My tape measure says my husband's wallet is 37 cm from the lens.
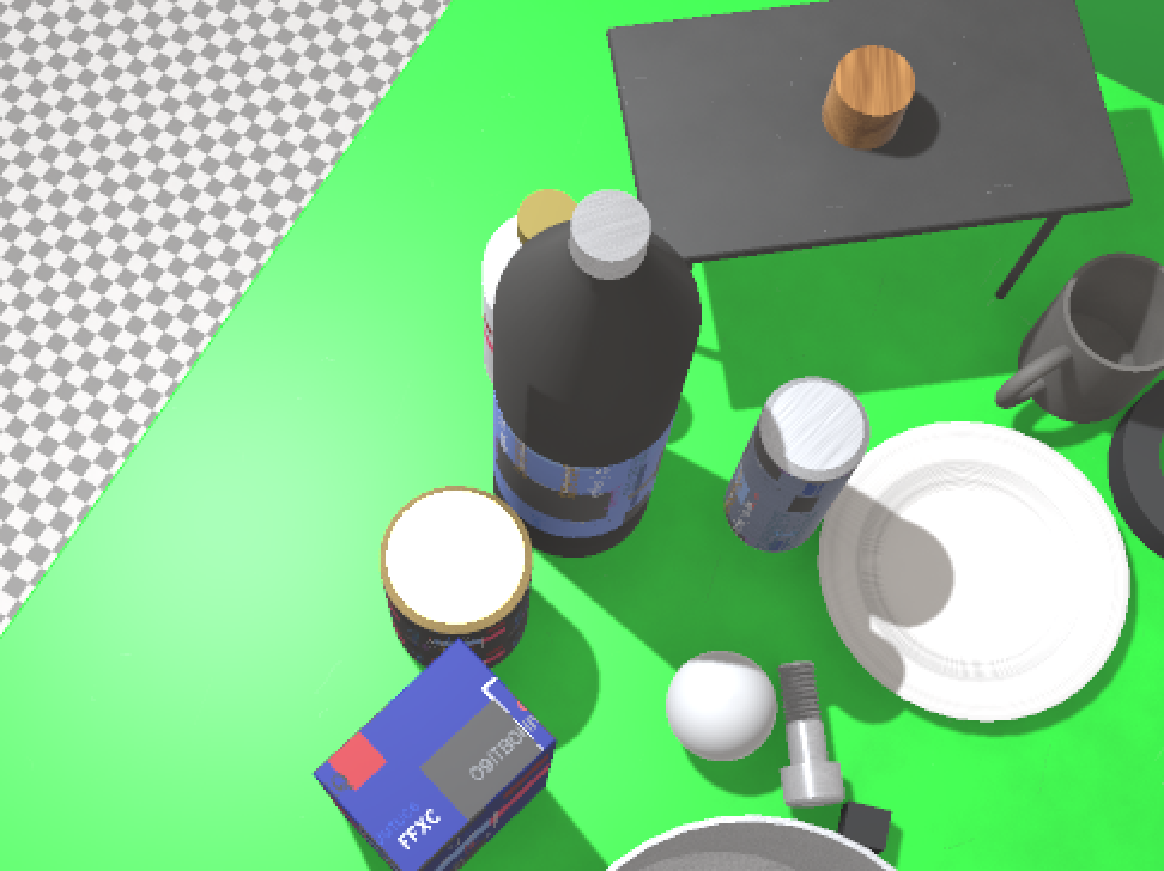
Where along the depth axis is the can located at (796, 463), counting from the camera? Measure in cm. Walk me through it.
Actual size ≈ 5.0 cm
Endpoints: (747, 441), (841, 488)
Apparent size = √((841 − 747)² + (488 − 441)²) = 105 px
Focal length ≈ 1640 px
Distance = focal length × actual size ÷ apparent size = 1640 × 5.0 ÷ 105 = 78.1 cm
